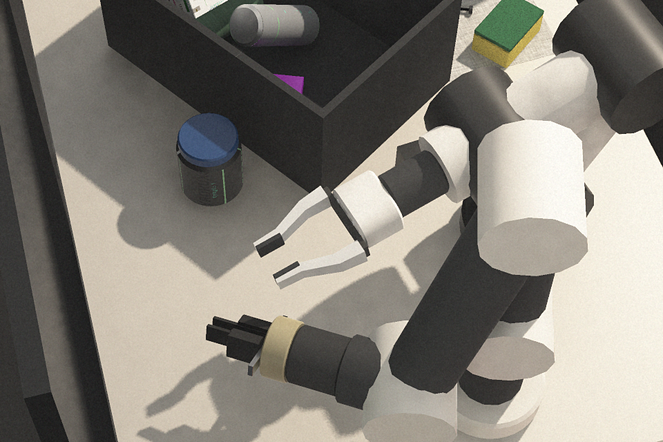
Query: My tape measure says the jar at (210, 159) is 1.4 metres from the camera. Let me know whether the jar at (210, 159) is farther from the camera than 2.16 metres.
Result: No
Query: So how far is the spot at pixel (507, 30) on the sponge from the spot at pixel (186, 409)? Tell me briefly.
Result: It comes to 0.6 metres.
